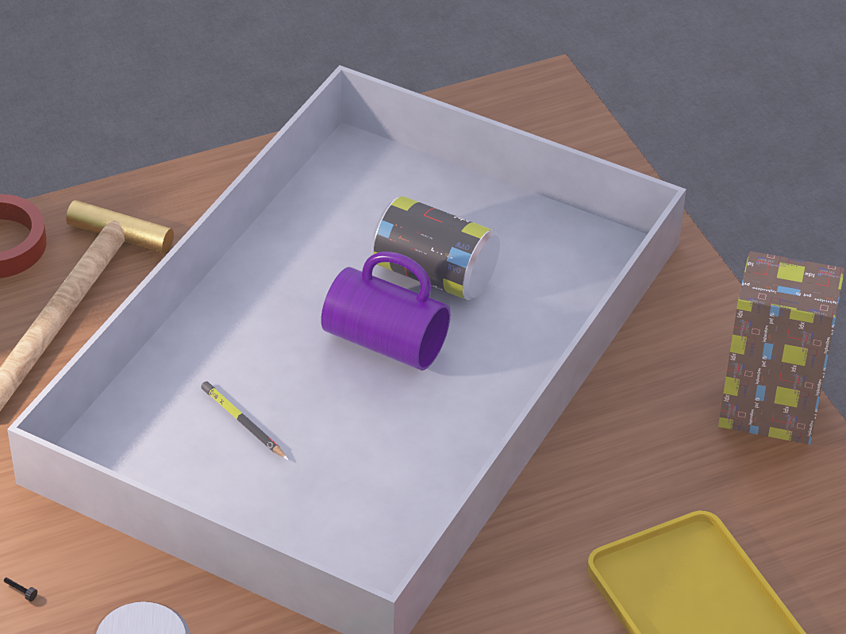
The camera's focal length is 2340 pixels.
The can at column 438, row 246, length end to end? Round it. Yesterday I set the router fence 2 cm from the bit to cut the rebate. ~12 cm
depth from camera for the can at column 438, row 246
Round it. ~229 cm
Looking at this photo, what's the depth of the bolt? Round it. ~206 cm
